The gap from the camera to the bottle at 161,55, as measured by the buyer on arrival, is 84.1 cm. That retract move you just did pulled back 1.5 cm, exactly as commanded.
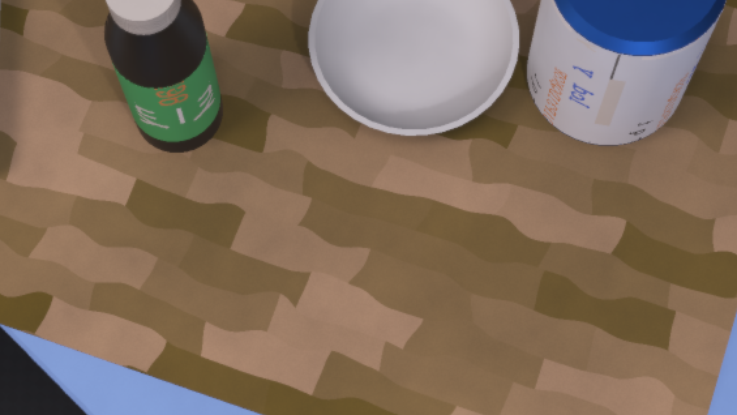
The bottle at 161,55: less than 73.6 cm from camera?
no

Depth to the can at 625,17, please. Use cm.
around 83.6 cm

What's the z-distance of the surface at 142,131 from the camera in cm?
around 95 cm

